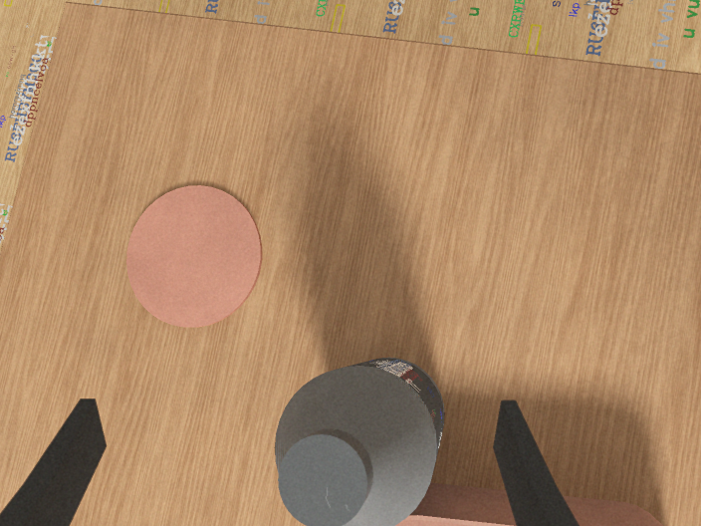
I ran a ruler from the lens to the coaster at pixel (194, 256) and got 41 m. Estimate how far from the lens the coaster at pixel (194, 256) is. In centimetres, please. I think there's been a mix-up: it looks like 40.9 cm, not 41 m.
